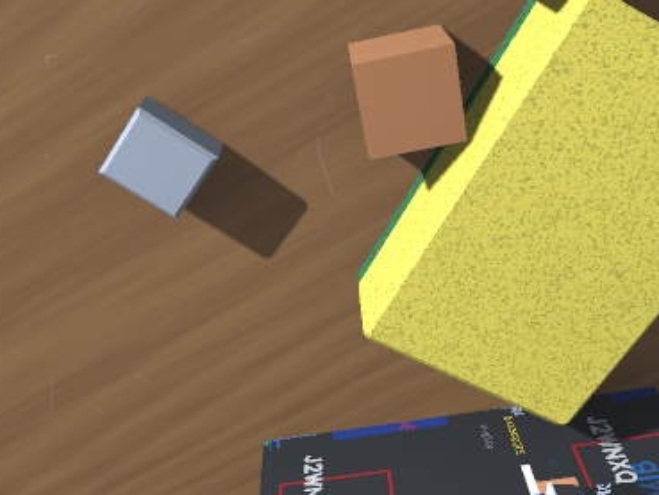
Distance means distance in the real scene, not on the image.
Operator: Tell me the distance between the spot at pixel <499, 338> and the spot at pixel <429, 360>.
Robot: about 2.1 centimetres
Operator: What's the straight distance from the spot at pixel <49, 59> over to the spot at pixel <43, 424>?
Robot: about 13.7 centimetres
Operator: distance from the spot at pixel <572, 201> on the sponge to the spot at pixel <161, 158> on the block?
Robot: about 11.6 centimetres
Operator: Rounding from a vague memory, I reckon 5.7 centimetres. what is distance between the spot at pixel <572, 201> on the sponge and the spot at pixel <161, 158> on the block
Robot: about 11.6 centimetres
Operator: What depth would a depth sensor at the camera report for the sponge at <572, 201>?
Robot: about 21.6 centimetres
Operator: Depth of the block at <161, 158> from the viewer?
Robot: about 23 centimetres
